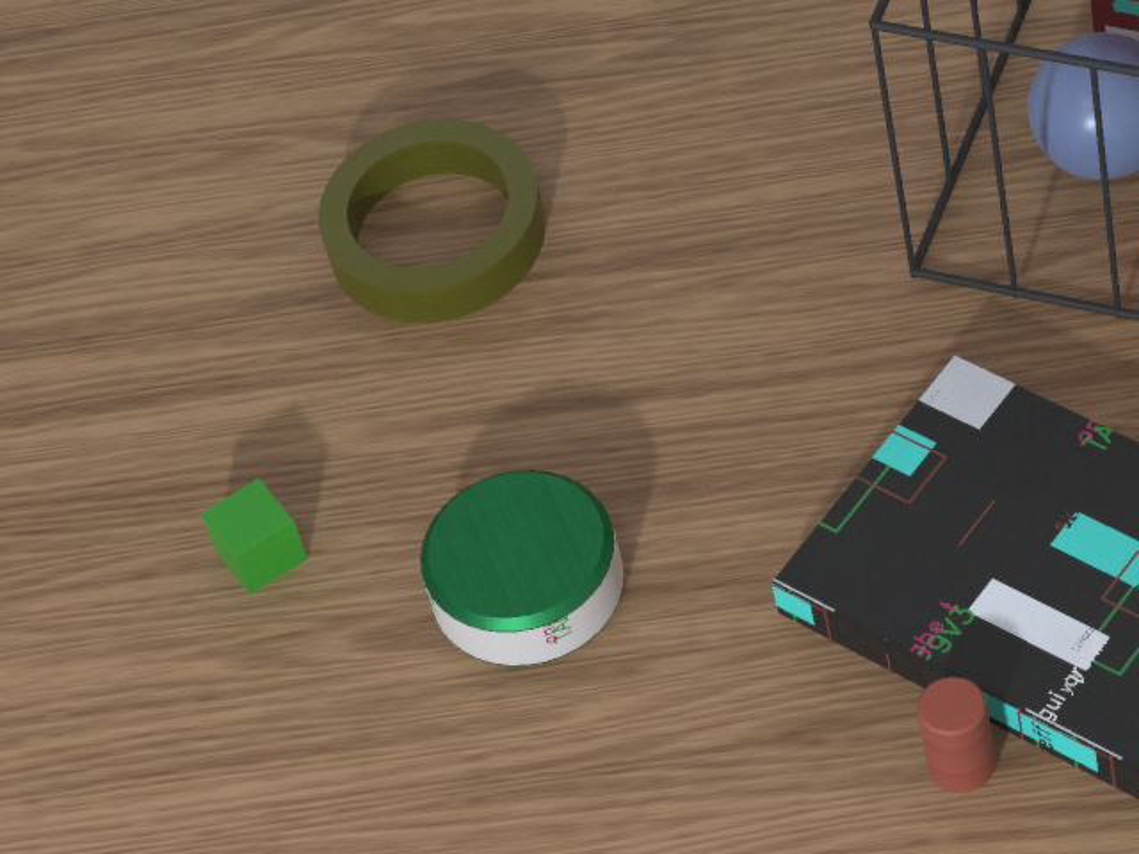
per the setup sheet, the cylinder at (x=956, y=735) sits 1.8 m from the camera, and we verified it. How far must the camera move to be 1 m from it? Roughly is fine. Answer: It works out to 0.8 m.
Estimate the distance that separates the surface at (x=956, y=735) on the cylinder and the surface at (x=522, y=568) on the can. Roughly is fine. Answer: Straight line: 0.2 m.
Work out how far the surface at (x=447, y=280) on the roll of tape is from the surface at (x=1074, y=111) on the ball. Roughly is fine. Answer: I get 0.3 m.
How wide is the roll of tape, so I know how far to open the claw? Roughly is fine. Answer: 0.1 m
